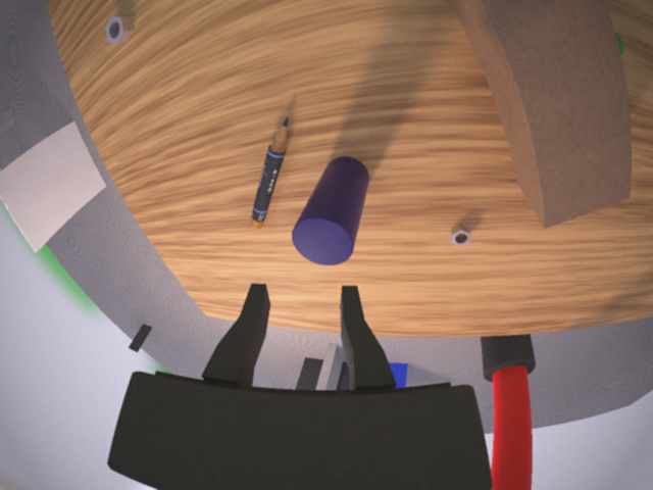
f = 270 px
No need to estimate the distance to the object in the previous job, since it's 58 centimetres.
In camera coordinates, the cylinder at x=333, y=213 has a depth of 14 centimetres.
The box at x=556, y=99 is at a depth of 8 centimetres.
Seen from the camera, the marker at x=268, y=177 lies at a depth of 21 centimetres.
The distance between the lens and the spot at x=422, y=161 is 18 centimetres.
